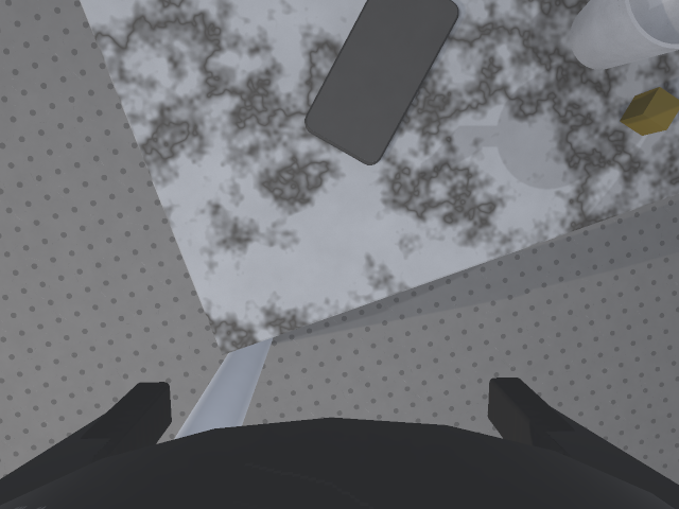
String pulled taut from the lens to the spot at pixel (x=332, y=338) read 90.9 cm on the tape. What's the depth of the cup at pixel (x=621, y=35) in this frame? 22 cm
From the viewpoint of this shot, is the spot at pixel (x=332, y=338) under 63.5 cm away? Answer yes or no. no
